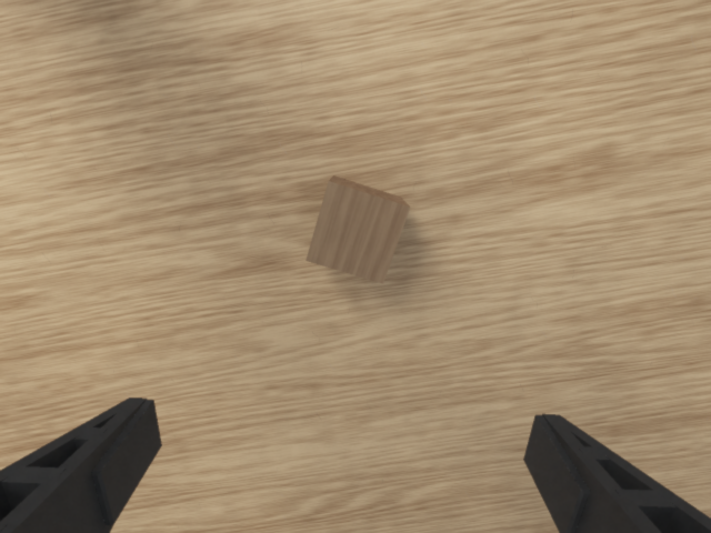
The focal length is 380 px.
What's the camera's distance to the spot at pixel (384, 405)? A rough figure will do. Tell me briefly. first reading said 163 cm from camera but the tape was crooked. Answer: Its depth is about 31 cm.
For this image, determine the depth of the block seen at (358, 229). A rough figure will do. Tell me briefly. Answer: The block seen at (358, 229) sits about 22 cm away.
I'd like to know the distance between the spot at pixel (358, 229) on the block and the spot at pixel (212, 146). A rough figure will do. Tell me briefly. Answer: My estimate is 12 cm.
